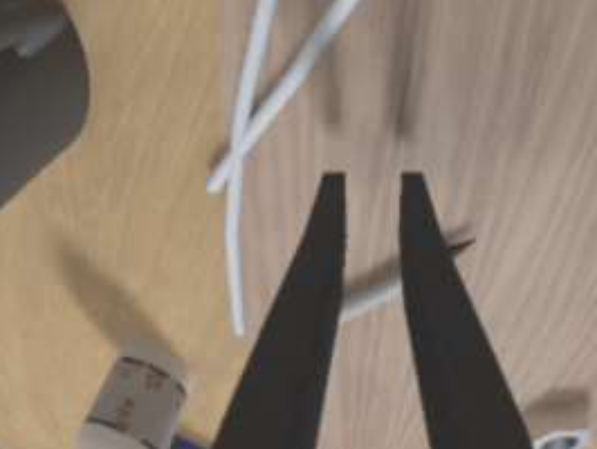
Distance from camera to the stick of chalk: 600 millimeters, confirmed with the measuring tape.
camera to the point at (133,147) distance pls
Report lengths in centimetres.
18.1
